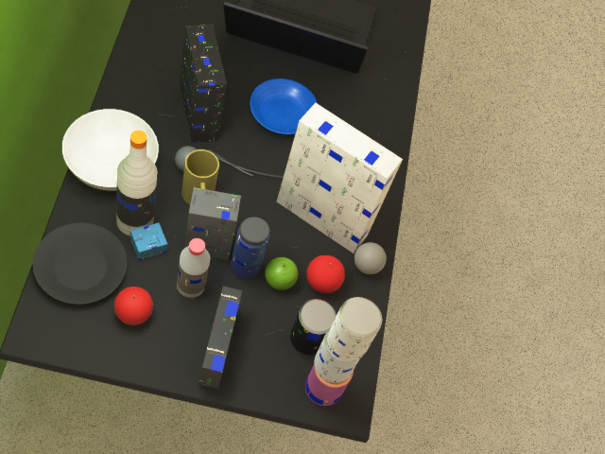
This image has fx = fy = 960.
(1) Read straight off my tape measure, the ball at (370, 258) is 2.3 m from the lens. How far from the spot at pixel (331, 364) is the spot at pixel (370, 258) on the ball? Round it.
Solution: I get 0.4 m.
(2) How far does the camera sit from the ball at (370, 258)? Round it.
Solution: 2.3 m.
